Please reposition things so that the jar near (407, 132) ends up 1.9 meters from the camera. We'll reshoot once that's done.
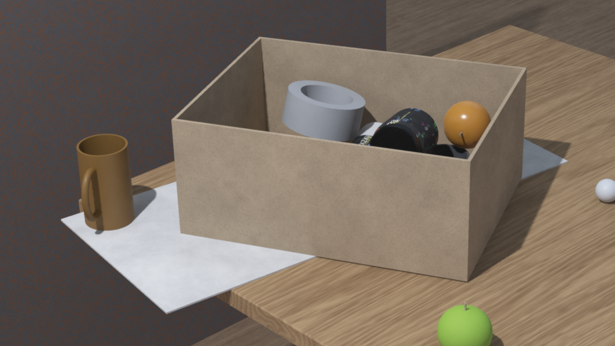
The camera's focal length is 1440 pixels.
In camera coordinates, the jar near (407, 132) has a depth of 1.84 meters.
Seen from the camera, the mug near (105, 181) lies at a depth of 1.93 meters.
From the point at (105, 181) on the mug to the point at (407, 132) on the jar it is 0.41 meters.
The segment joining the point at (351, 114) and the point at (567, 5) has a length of 2.49 meters.
